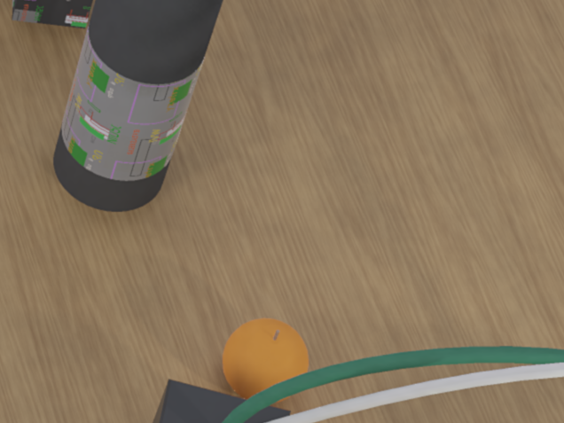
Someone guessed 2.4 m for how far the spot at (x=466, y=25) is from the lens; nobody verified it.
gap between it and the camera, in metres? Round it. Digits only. 2.2
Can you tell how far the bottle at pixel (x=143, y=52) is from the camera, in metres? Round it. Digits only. 1.8
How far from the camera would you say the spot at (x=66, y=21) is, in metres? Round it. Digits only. 2.1
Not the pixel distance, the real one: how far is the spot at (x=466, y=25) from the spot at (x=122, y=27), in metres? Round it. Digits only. 0.5
